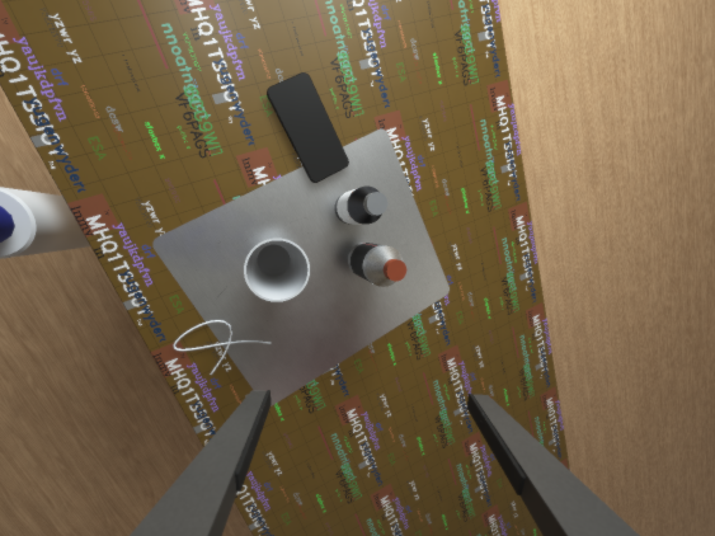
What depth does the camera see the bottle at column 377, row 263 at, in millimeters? 417 mm
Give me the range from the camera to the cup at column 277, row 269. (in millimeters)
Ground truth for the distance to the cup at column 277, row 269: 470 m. I think there's been a mix-up: it looks like 472 mm, not 470 m.
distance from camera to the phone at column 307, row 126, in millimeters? 452 mm
